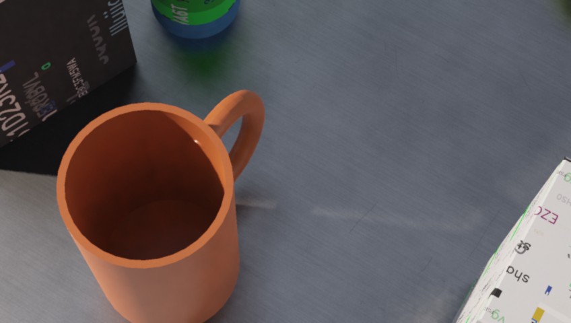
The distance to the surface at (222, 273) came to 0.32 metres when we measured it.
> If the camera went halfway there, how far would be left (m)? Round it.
0.16 metres.
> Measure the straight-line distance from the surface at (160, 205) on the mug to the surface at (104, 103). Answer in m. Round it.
0.05 metres.
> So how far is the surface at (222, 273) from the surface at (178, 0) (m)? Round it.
0.1 metres.
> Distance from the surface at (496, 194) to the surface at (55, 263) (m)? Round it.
0.15 metres.
